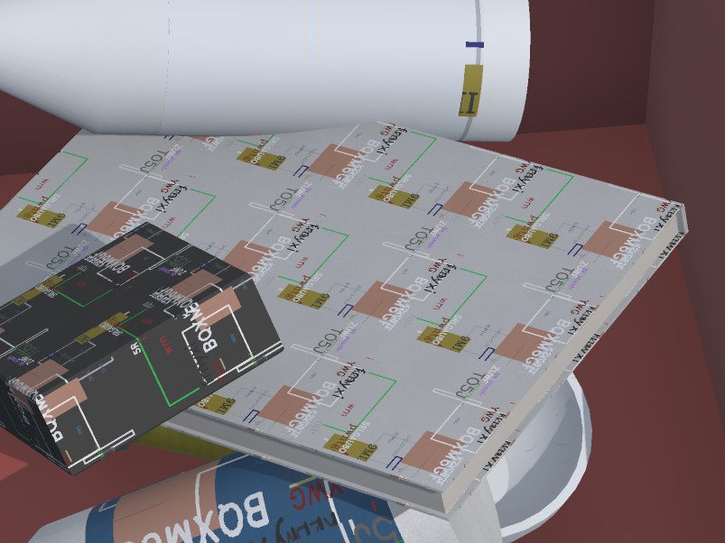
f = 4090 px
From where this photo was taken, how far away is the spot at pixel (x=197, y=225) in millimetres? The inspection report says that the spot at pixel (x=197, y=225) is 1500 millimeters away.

1500 millimeters

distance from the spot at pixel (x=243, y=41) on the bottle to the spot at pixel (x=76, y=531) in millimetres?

192 millimeters

